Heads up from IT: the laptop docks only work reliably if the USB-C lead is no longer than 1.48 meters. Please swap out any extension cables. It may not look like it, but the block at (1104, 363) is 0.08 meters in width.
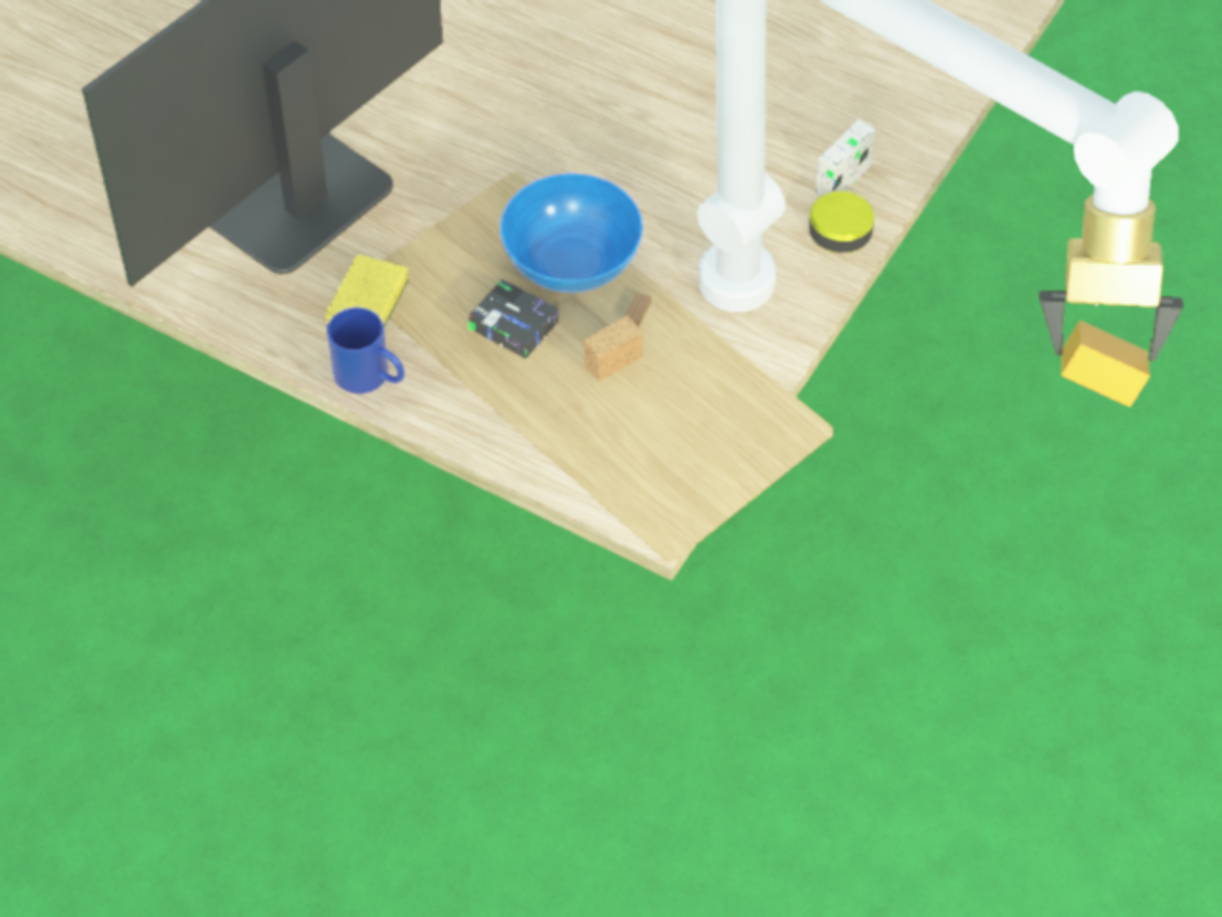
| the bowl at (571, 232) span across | 0.23 meters |
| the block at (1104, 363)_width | 0.08 meters |
